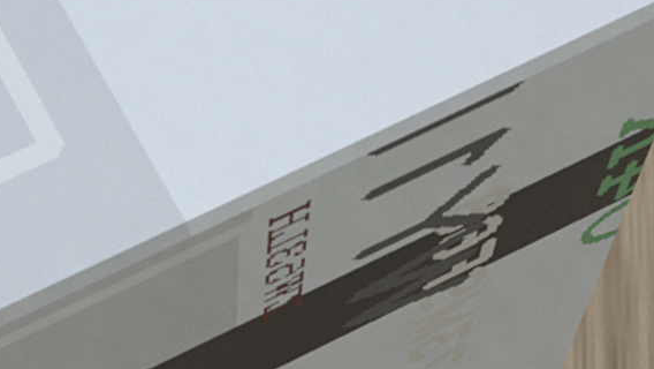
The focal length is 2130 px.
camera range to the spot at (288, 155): 14 centimetres.
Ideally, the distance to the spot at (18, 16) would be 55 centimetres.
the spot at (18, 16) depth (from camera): 15 centimetres.
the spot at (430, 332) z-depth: 18 centimetres.
